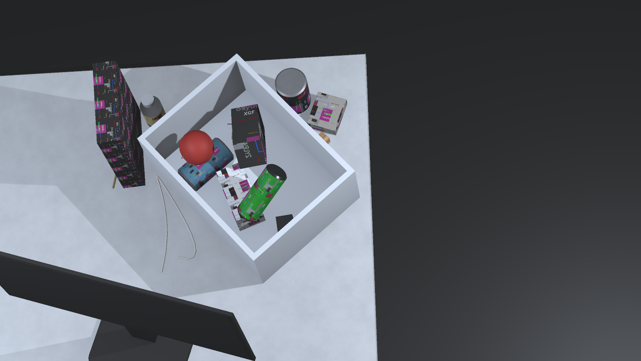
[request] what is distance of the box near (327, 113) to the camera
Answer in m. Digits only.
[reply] 3.75
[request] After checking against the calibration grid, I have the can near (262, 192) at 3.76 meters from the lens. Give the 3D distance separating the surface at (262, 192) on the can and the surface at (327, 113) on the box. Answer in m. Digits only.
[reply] 0.32
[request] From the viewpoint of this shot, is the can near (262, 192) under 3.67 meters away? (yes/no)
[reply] no
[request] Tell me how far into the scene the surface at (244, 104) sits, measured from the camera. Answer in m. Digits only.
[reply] 4.03
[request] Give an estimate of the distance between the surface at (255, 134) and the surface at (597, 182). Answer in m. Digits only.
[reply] 1.22
